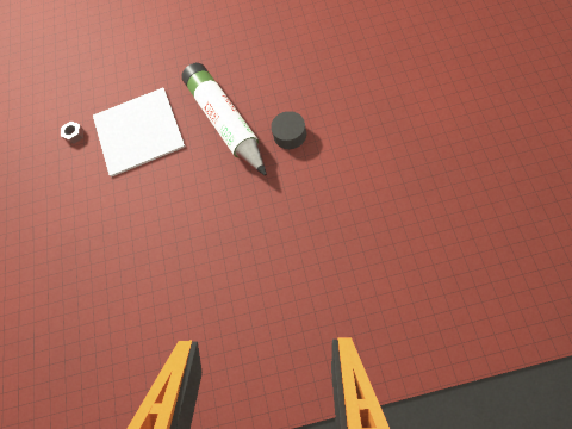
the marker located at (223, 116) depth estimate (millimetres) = 321
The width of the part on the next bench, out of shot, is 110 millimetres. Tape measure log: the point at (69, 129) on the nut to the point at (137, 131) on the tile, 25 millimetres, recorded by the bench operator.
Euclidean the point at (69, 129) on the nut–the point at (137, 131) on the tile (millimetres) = 25
